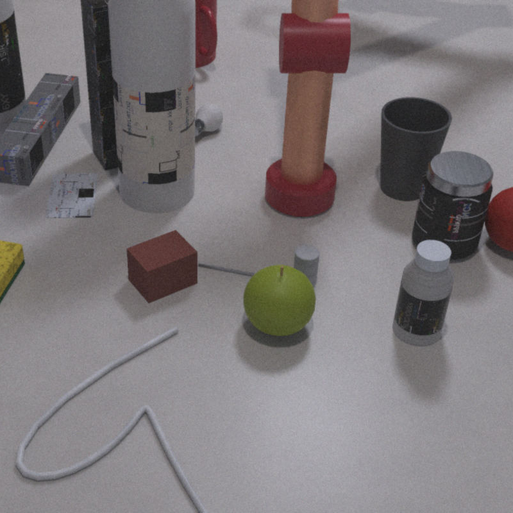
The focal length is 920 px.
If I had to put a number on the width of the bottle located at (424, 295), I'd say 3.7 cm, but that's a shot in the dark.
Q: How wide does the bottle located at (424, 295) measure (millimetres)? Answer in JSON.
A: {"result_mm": 45}
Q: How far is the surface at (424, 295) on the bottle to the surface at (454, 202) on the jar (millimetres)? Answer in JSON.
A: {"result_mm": 134}
